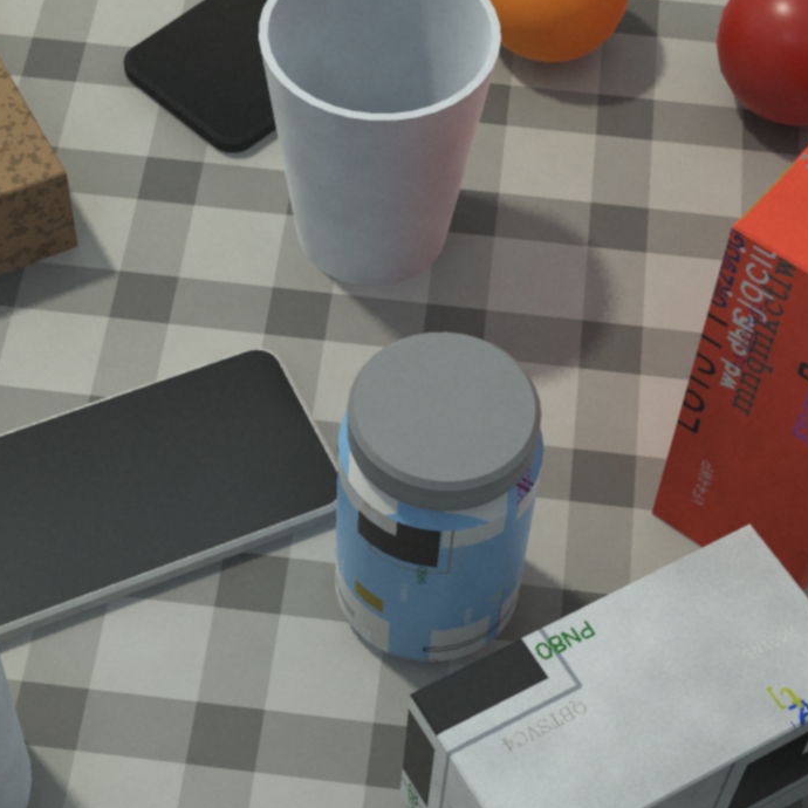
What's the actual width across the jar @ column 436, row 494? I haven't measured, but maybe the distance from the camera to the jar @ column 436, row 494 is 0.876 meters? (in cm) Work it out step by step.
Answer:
Distance ≈ 58.5 cm
Edge pixels: (338, 494), (536, 499)
Apparent size = √((536 - 338)² + (499 - 494)²) = 198 px
Focal length ≈ 1930 px
True size = distance × apparent size / focal length = 58.5 × 198 / 1930 = 6.0 cm
